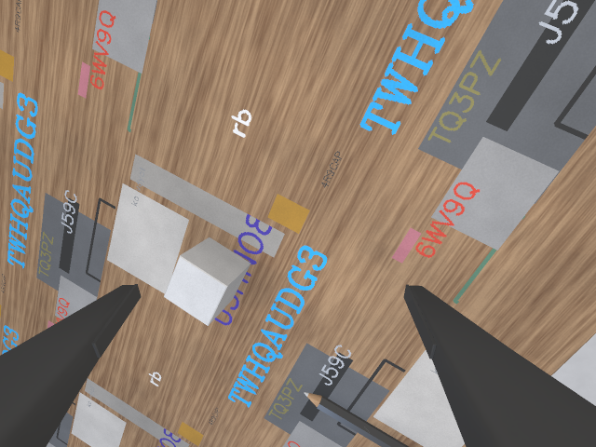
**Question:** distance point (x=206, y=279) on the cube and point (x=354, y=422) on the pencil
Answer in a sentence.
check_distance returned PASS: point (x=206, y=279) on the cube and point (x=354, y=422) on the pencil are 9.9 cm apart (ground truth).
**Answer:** I get 9.9 cm.

